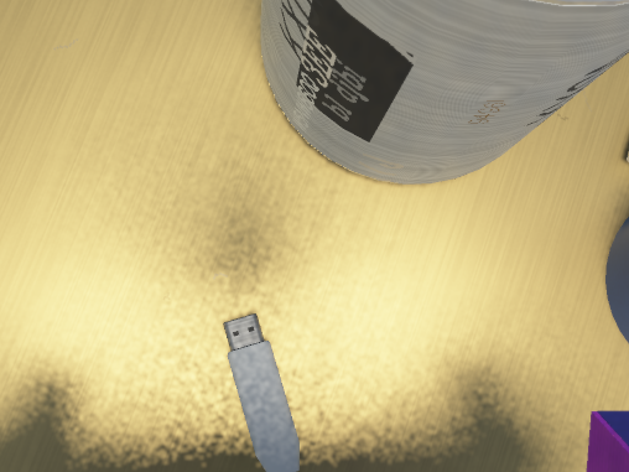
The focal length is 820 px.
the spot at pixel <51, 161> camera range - 7.8 in.
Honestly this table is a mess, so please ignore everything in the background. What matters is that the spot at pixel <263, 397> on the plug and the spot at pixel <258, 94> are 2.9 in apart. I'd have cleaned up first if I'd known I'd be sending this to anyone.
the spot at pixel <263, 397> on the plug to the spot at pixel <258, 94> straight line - 2.9 in.
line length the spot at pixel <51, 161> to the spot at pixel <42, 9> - 1.5 in.
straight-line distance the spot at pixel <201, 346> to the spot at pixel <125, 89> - 2.6 in.
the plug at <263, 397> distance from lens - 7.3 in.
